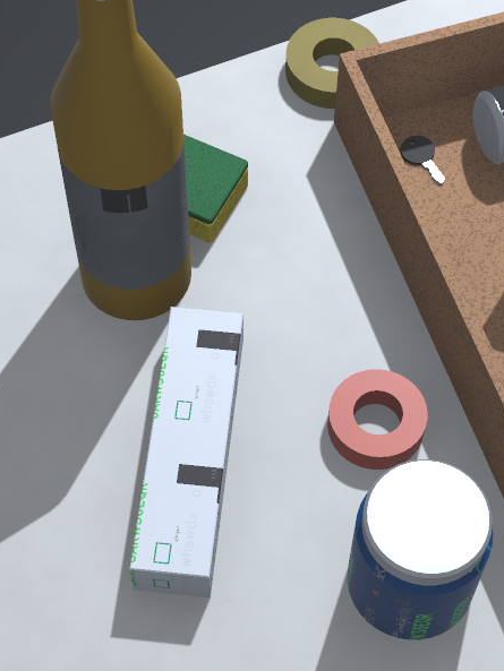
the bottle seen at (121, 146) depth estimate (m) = 0.834
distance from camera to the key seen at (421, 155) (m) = 1.061
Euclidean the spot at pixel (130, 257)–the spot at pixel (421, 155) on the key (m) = 0.251
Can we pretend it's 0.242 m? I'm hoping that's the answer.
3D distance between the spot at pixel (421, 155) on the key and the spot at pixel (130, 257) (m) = 0.251
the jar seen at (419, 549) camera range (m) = 0.804
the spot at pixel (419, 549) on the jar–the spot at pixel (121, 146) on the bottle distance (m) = 0.281
